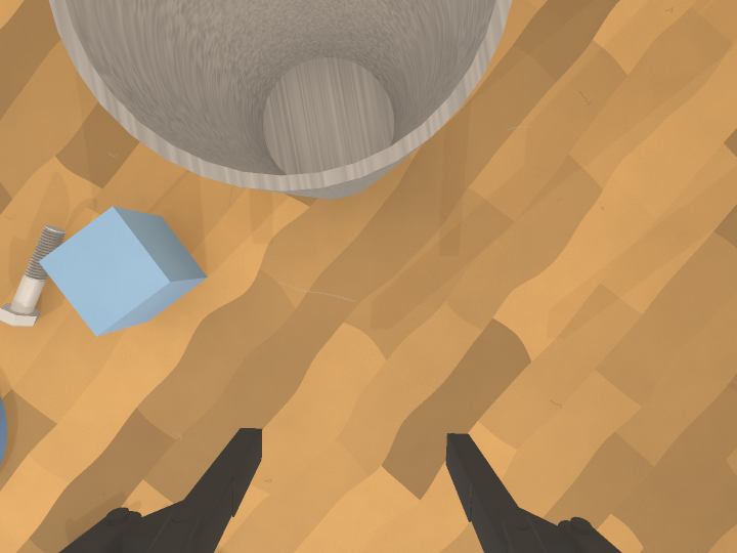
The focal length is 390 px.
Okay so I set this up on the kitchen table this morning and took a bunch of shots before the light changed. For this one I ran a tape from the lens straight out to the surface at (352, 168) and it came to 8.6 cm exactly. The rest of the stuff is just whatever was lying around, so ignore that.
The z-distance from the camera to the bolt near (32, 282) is 18.9 cm.
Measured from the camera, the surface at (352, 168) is 8.6 cm away.
